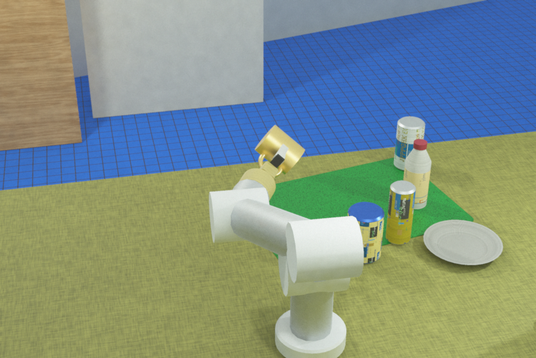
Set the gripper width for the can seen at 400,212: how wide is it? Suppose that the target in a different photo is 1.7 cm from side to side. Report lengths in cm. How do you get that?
Distance: about 175.0 cm
Edges: (387, 211), (412, 214)
Size in the image = sqrt((412 - 387)^2 + (214 - 211)^2) = 25 px
Focal length: about 840 px
Physical size = distance * size in the image / focal length = 175.0 * 25 / 840 = 5.2 cm
